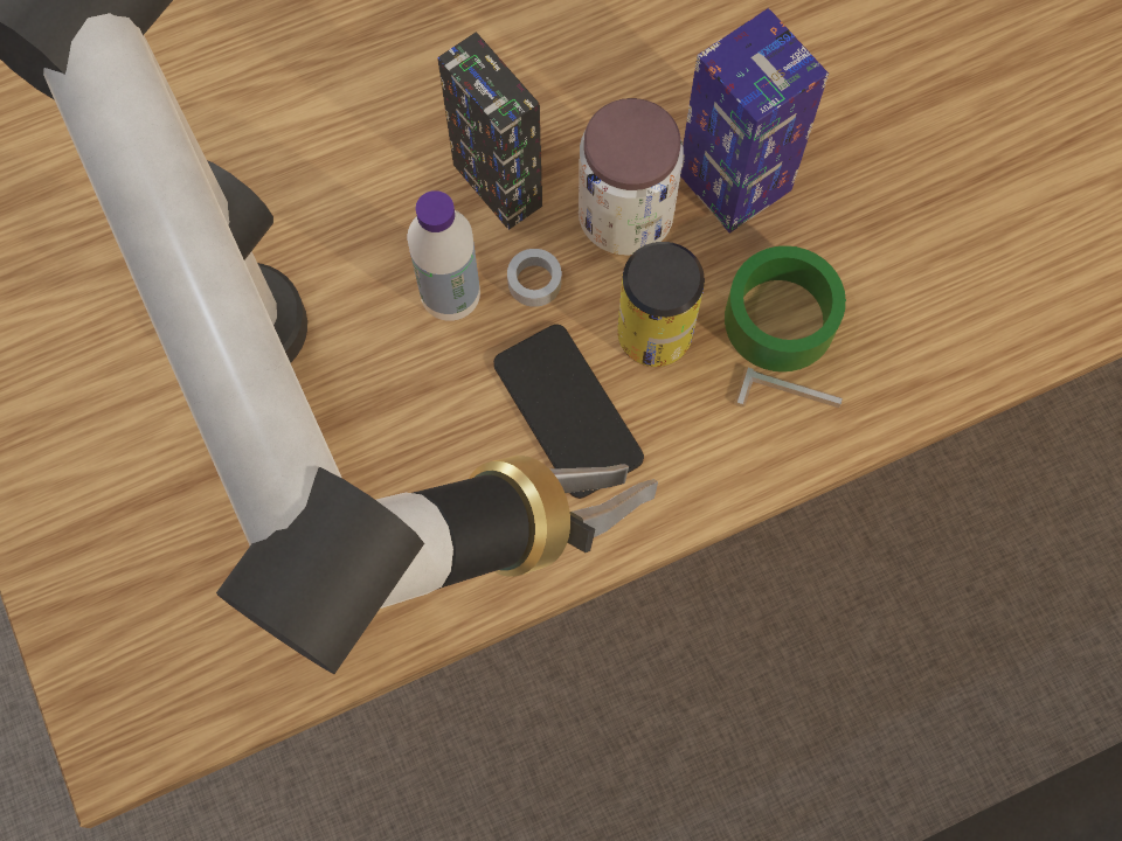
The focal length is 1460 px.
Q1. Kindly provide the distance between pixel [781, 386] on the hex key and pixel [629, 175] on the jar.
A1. About 23 centimeters.

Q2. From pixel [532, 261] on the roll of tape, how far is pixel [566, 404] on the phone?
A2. About 13.8 centimeters.

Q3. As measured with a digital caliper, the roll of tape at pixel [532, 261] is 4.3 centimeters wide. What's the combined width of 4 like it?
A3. 17.2 centimeters.

